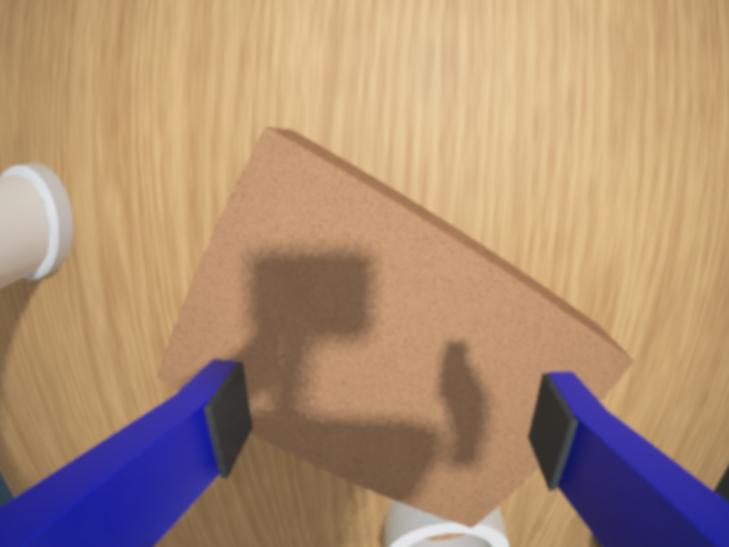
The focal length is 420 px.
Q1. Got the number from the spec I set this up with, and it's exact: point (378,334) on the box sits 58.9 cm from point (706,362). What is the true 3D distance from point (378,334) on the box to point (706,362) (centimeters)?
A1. 58.9 cm

